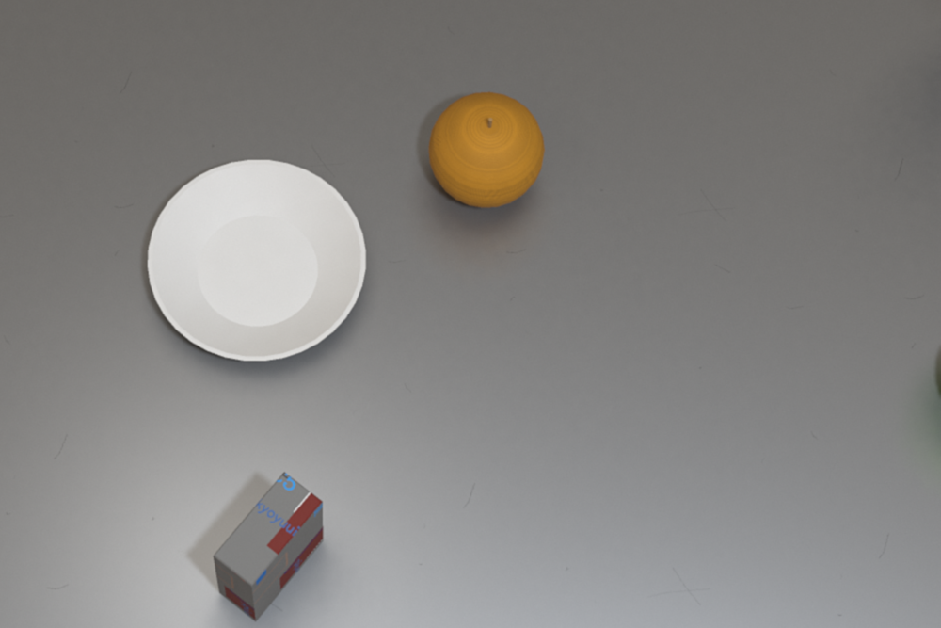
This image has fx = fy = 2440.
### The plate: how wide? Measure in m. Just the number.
0.14

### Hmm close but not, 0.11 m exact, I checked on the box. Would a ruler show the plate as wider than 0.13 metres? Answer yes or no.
no

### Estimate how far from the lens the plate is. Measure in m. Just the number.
1.25

